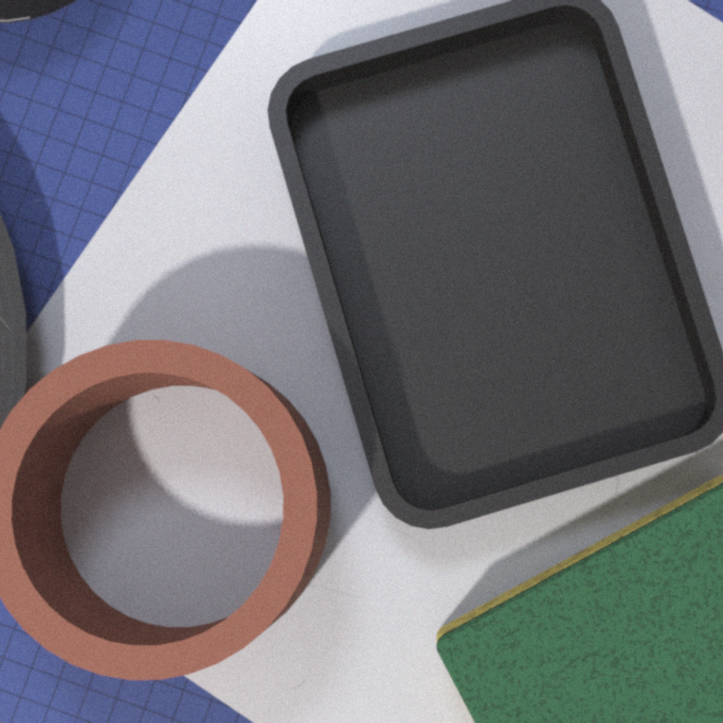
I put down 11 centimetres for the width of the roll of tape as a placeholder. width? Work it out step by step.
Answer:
Depth: about 36.6 cm
Edges: (16, 619), (283, 396)
Size in the image = sqrt((283 - 16)^2 + (619 - 396)^2) = 348 px
Focal length: about 1310 px
True size = depth * size in the image / focal length = 36.6 * 348 / 1310 = 9.7 cm
